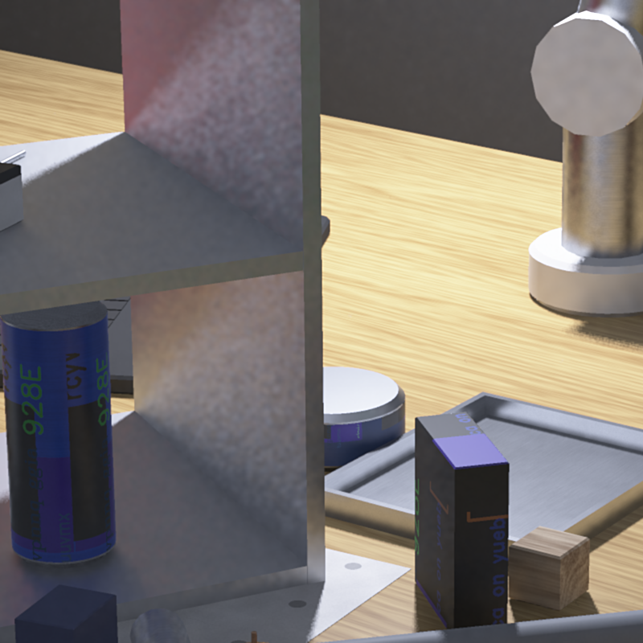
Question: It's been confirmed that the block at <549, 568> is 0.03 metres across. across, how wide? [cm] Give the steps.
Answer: Physical size = 3.0 cm (from the question)
There's nothing to calculate: the width is 3.0 cm.
